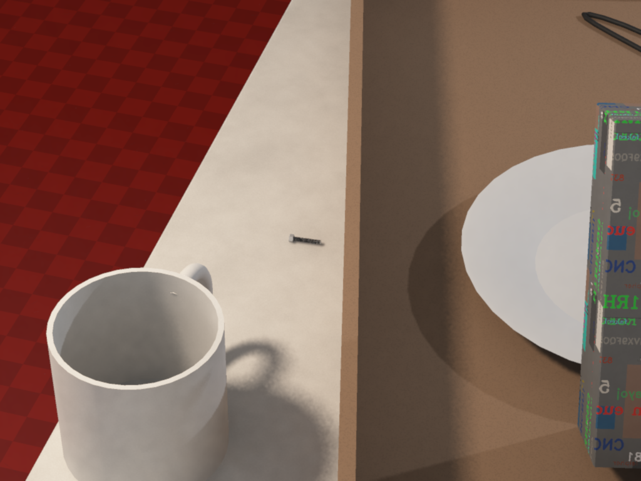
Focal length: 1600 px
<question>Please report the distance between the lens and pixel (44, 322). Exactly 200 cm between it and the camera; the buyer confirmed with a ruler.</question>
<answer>200 cm</answer>
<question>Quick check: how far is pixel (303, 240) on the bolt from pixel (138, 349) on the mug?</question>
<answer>15.9 cm</answer>
